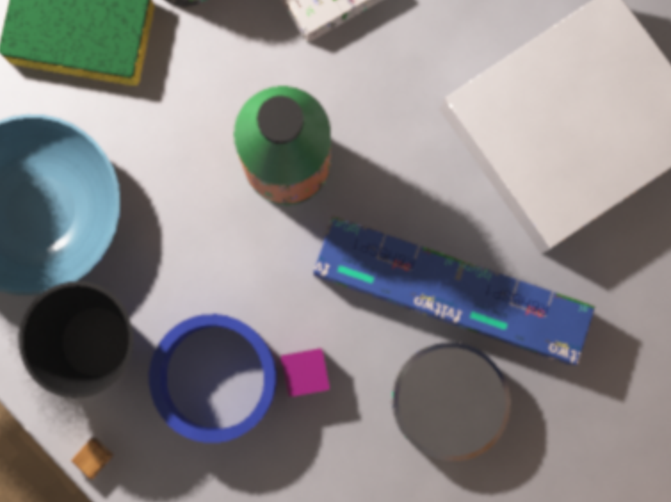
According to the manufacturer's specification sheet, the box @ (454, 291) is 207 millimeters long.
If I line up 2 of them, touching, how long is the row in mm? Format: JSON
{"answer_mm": 414}
